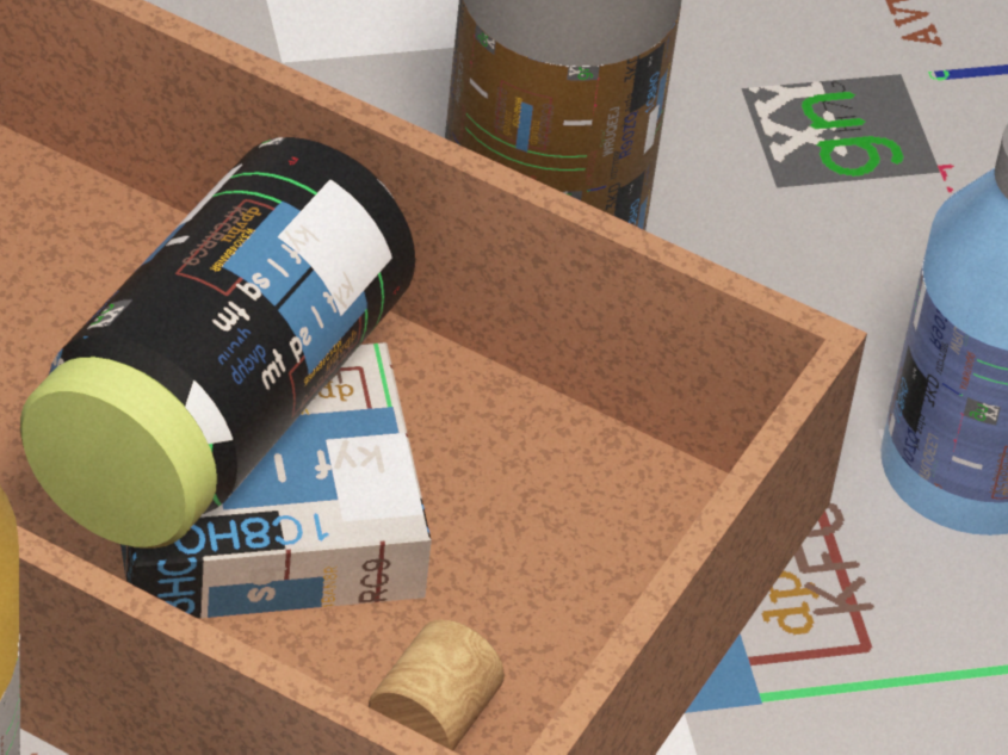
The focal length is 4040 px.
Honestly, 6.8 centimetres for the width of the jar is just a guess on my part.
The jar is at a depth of 110.7 centimetres.
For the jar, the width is 6.1 centimetres.
